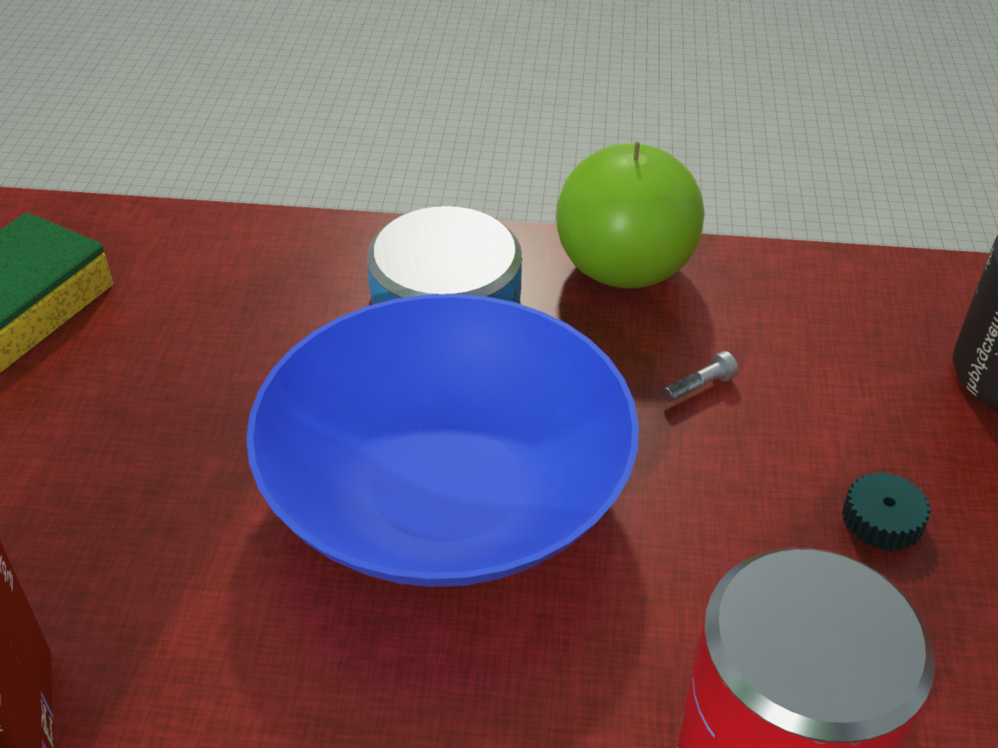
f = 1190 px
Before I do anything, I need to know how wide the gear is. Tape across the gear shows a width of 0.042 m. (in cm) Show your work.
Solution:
Actual size = 4.2 cm (as stated)
There's nothing to calculate: the width is 4.2 cm.
